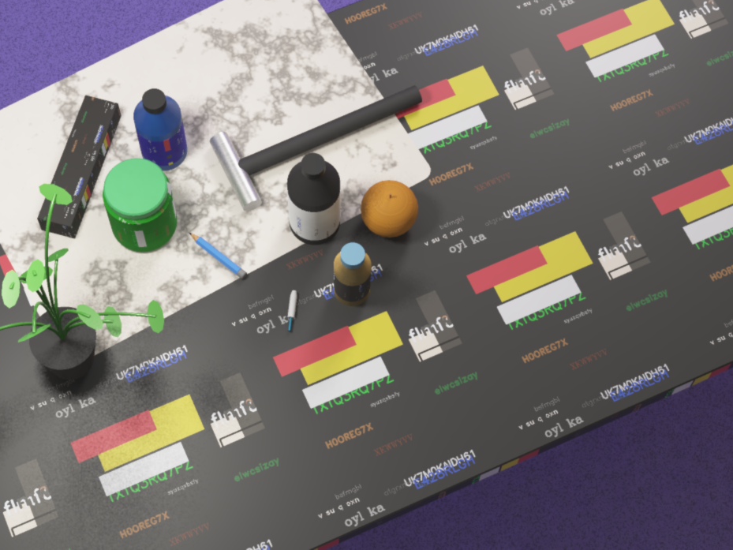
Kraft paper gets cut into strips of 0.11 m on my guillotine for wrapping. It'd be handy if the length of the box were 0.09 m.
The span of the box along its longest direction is 0.19 m.
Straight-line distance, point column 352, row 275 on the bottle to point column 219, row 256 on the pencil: 0.2 m.
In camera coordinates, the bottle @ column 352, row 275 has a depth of 2.07 m.
